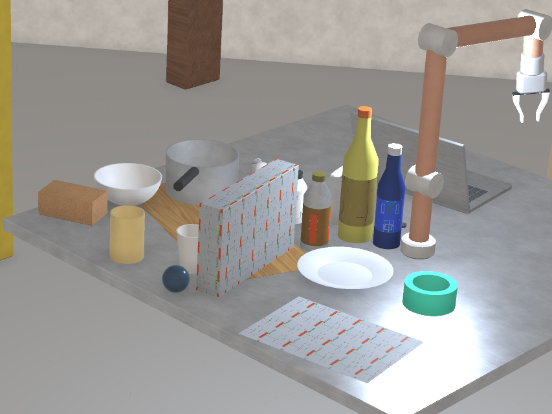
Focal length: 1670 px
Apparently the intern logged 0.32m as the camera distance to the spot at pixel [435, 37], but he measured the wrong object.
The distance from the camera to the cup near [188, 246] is 3.45m.
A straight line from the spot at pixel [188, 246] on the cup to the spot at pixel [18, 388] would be 1.11m long.
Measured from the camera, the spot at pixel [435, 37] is 3.41m away.
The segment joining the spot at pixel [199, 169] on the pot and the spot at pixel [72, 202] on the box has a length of 0.3m.
